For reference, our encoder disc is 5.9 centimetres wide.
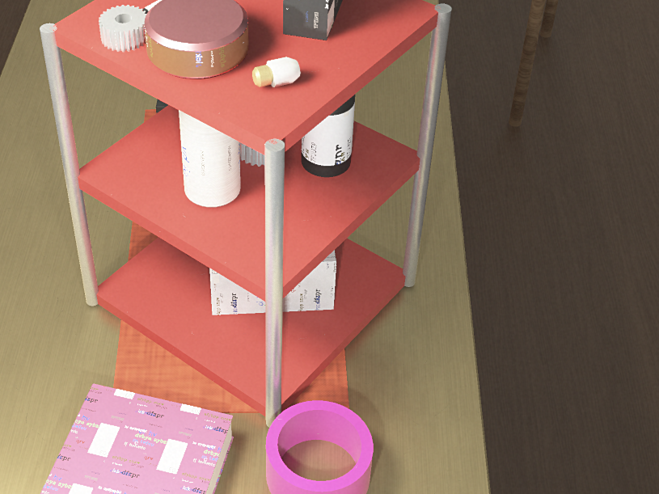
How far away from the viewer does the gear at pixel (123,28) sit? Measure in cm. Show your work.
Real size ≈ 3.7 cm
Edge pixels: (99, 28), (144, 28)
Size in the image = 144 - 99 = 45 px
Focal length ≈ 1090 px
Depth = focal length · real size / size in the image = 1090 · 3.7 / 45 = 89.6 cm
